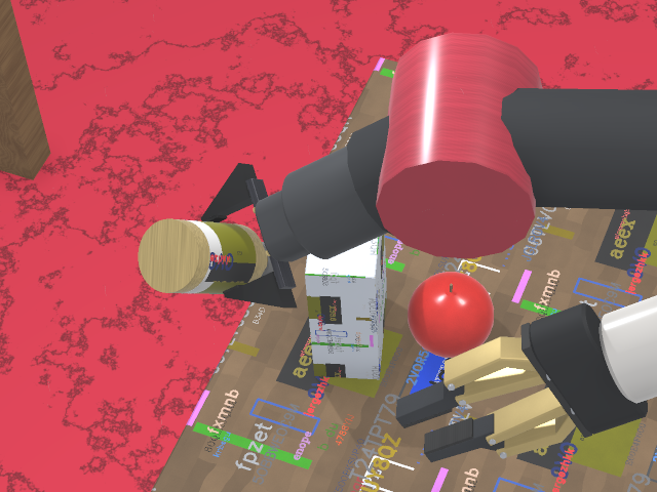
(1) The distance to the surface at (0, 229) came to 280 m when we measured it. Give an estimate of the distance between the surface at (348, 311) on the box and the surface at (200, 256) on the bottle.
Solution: 27.8 cm
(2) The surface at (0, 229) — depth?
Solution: 280 m can't be right. It looks like about 280.2 cm.
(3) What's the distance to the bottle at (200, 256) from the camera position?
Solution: 129.8 cm
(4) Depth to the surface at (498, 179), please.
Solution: 119.3 cm
